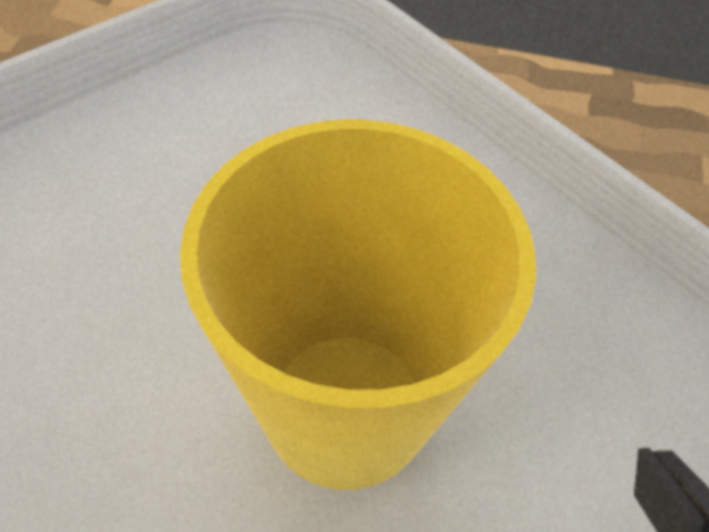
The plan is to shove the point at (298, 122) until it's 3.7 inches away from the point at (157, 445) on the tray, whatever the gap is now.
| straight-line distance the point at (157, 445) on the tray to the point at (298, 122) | 5.1 inches |
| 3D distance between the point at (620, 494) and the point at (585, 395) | 1.1 inches |
